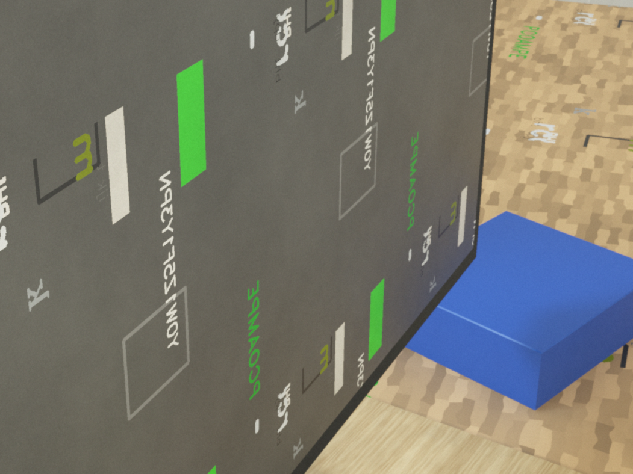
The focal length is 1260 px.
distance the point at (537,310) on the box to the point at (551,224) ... 0.223 m
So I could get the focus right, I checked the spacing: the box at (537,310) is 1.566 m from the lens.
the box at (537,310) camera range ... 1.566 m
